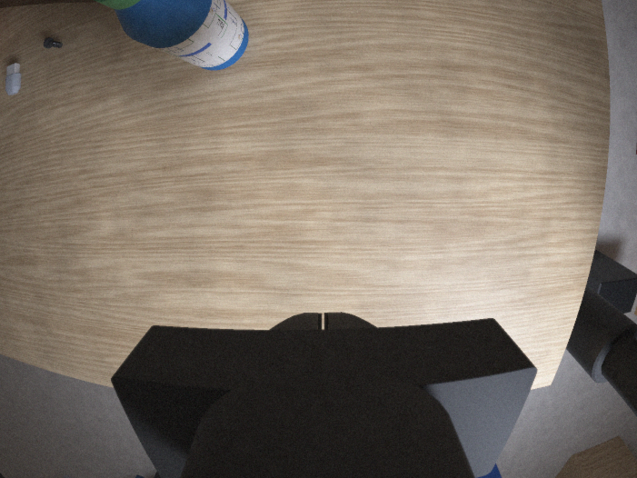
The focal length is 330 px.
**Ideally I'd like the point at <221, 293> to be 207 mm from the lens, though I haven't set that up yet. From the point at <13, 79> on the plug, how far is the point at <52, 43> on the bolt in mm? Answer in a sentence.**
A straight line from the point at <13, 79> on the plug to the point at <52, 43> on the bolt would be 65 mm long.

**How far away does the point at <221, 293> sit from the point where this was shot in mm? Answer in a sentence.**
The camera sees the point at <221, 293> at a depth of 281 mm.

